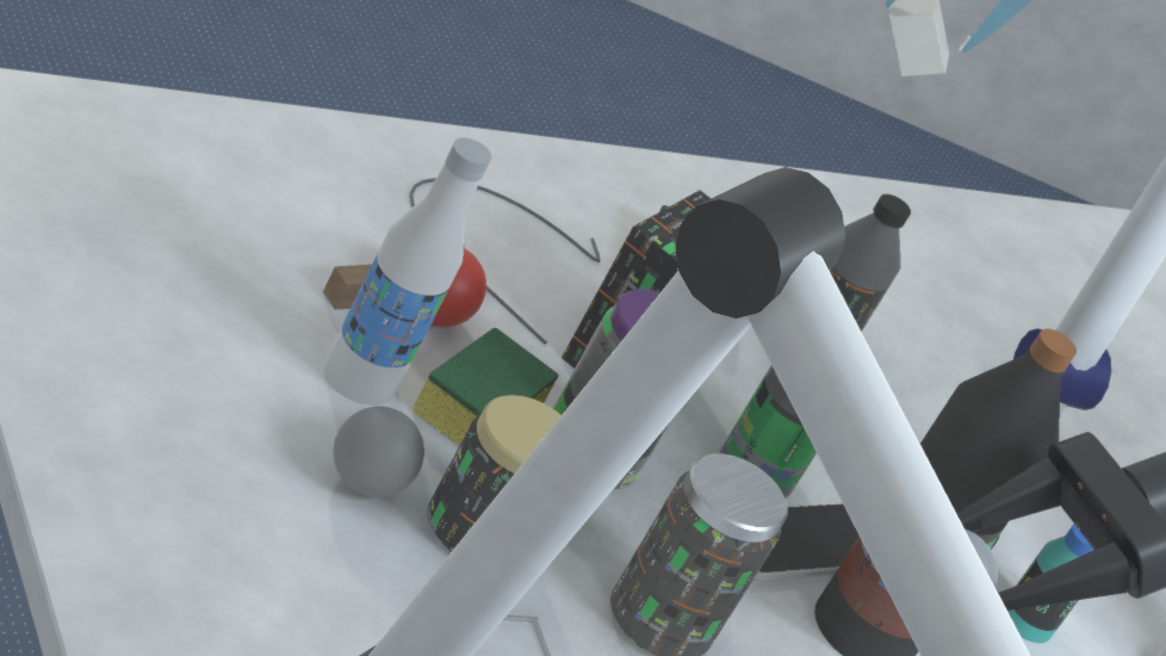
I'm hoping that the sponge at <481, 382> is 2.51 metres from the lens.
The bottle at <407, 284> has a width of 0.06 metres.
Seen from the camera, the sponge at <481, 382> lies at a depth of 2.13 metres.
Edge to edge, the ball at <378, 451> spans 0.07 metres.
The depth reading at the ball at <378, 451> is 1.99 metres.
